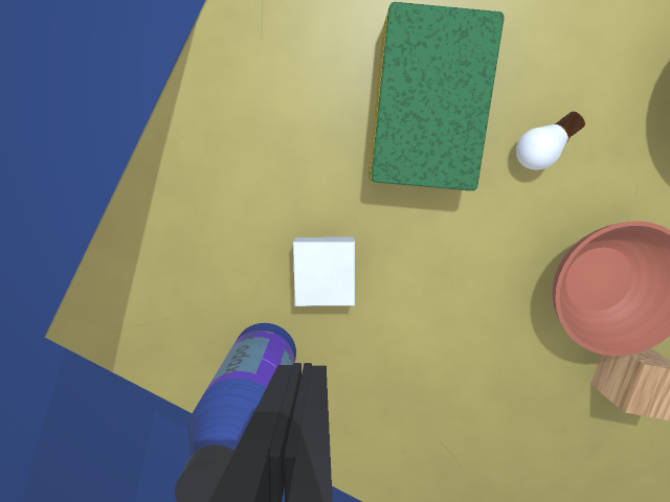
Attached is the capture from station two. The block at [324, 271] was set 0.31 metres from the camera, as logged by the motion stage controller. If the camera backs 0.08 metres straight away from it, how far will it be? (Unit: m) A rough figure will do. 0.39 metres
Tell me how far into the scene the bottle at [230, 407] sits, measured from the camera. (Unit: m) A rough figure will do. 0.23 metres
